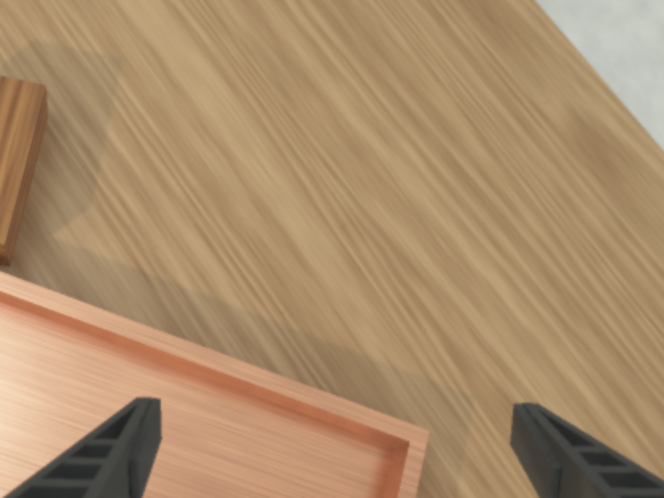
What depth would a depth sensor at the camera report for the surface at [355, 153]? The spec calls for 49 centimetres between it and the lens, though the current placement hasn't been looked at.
42 centimetres.
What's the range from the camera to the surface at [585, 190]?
46 centimetres.
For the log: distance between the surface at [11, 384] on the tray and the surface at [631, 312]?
33 centimetres.
